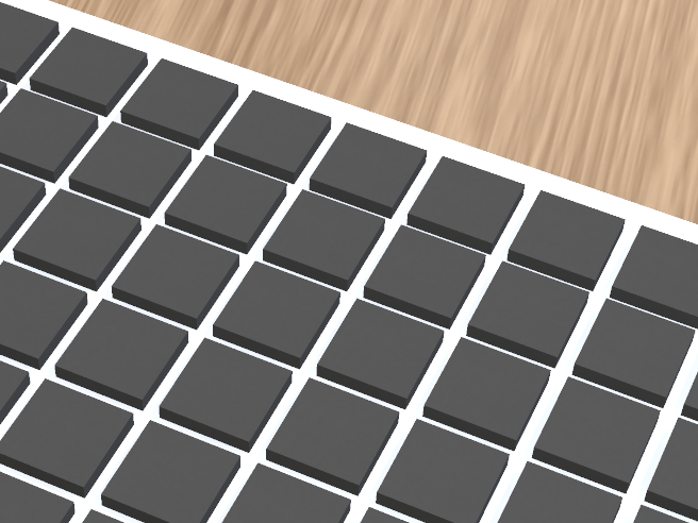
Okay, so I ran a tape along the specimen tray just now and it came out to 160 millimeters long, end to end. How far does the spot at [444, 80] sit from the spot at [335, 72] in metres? 0.022 m.
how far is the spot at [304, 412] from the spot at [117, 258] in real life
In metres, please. 0.047 m.
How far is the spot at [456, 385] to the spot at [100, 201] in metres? 0.074 m.
